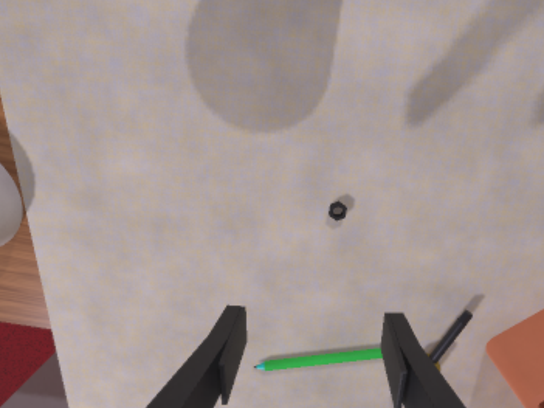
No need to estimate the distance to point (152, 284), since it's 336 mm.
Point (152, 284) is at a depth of 336 mm.
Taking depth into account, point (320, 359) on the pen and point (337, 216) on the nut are 160 mm apart.
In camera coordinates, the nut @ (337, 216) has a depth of 286 mm.
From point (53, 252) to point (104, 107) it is 150 mm.
